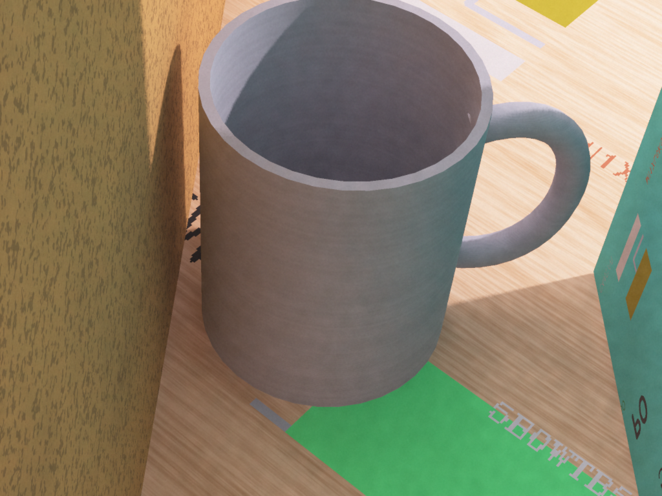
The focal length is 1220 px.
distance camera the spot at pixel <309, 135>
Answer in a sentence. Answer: The camera depth at the spot at pixel <309, 135> is 38 cm.
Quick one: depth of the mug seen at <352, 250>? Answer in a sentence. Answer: The mug seen at <352, 250> sits 31 cm from the camera.
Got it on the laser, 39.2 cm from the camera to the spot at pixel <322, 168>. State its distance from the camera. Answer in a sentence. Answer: The distance between the lens and the spot at pixel <322, 168> is 39.2 cm.
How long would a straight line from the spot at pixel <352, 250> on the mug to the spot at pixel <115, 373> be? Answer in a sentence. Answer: The direct distance between the spot at pixel <352, 250> on the mug and the spot at pixel <115, 373> works out to 7 cm.
